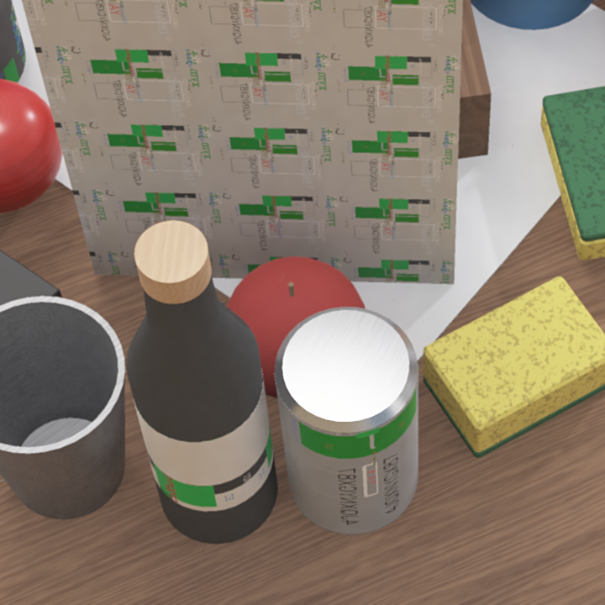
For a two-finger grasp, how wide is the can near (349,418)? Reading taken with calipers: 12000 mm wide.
It looks closer to 64 mm, so I'd double-check that 12000 mm.
